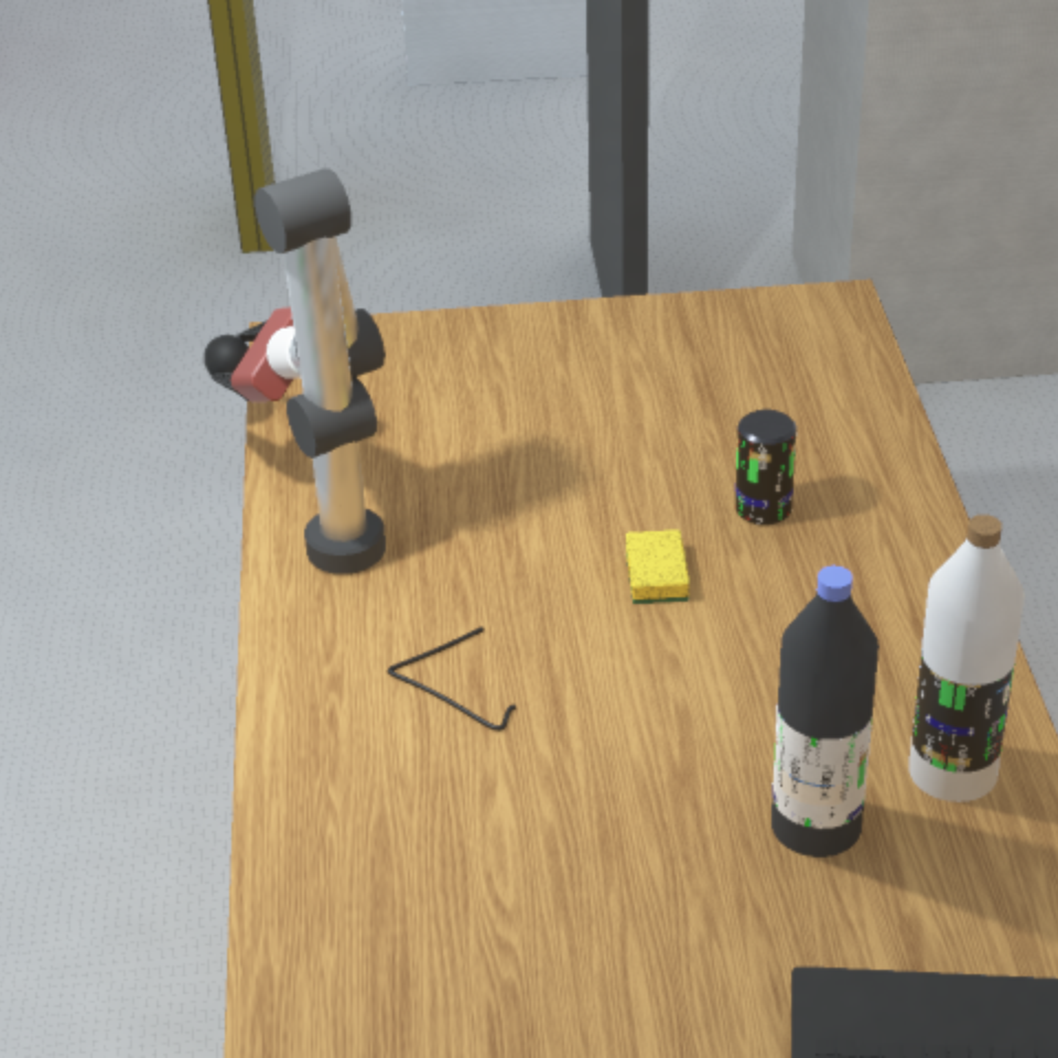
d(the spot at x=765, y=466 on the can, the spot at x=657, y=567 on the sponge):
0.6 feet
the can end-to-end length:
0.4 feet
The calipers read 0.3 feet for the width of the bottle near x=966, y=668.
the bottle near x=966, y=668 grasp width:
0.3 feet
